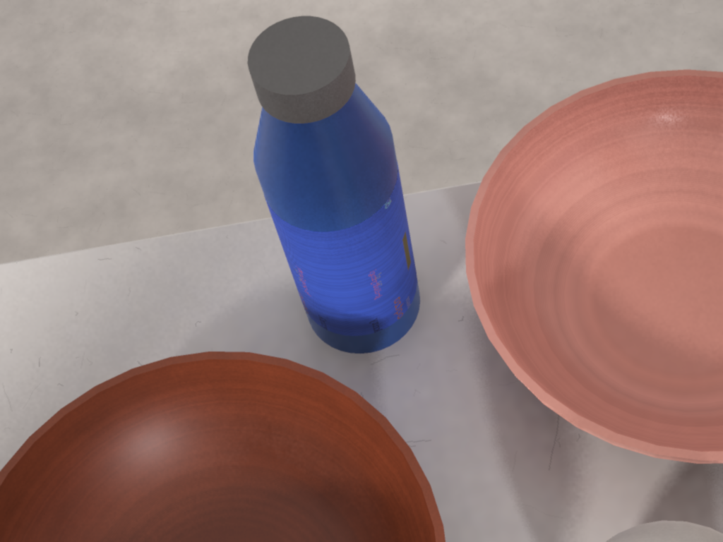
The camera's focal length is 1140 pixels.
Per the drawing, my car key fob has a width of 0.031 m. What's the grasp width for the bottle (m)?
0.044 m.

